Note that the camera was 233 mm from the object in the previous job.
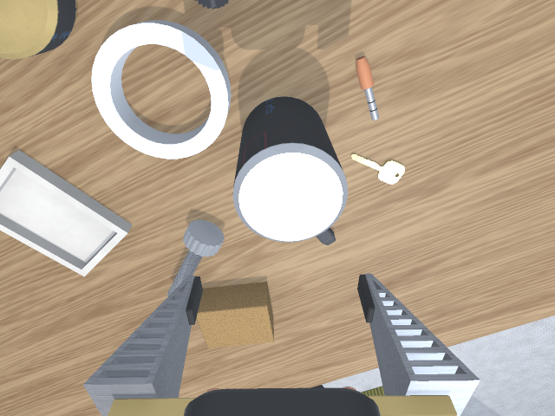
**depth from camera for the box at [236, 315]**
382 mm.

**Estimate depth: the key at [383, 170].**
326 mm.

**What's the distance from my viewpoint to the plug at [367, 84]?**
274 mm.

